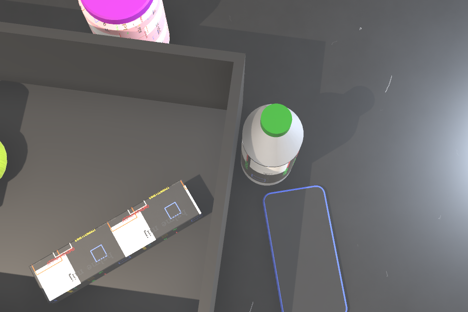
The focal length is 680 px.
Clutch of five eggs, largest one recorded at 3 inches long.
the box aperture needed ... 2 inches
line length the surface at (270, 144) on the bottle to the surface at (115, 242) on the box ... 9 inches
